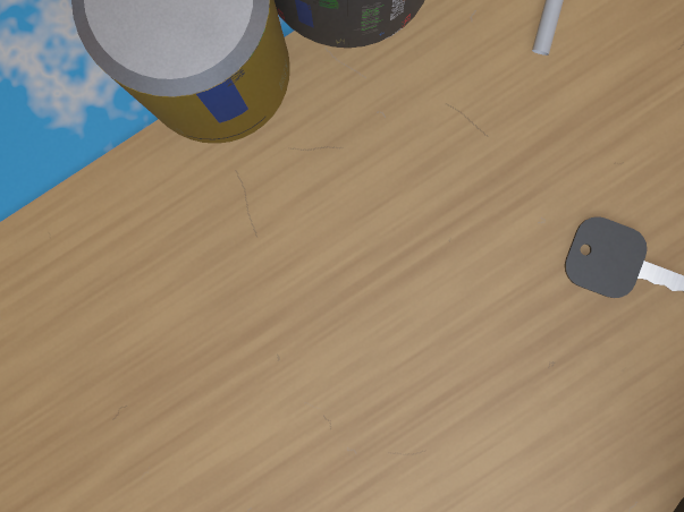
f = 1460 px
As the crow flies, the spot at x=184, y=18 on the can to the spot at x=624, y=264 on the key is 8 in.
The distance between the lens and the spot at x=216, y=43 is 15.2 in.
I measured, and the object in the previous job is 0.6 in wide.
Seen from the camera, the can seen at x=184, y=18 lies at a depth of 15.2 in.
